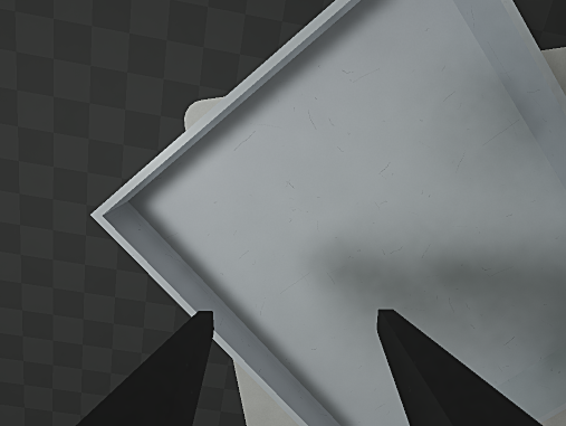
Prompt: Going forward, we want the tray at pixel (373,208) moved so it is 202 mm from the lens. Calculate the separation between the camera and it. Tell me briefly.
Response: Depth: 215 mm.

